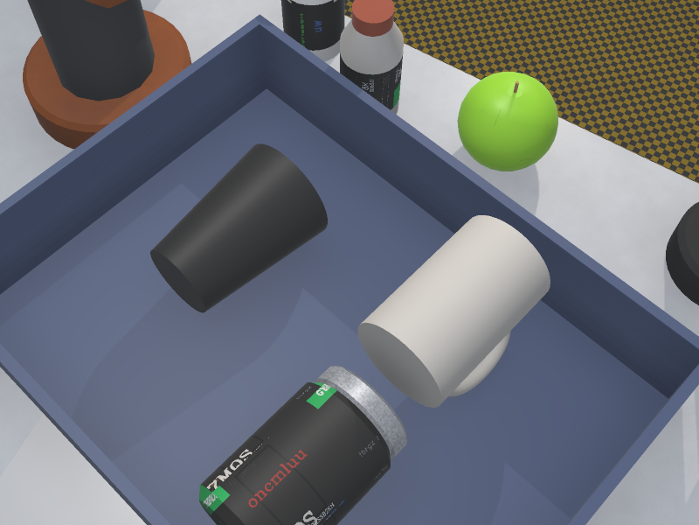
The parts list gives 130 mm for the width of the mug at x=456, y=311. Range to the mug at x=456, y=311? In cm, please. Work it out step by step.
Real size = 13.0 cm (given)
Edge pixels: (391, 381), (532, 246)
Apparent size = √((532 - 391)² + (381 - 246)²) = 195 px
Focal length ≈ 900 px
Depth = focal length · real size / apparent size = 900 · 13.0 / 195 = 60.0 cm
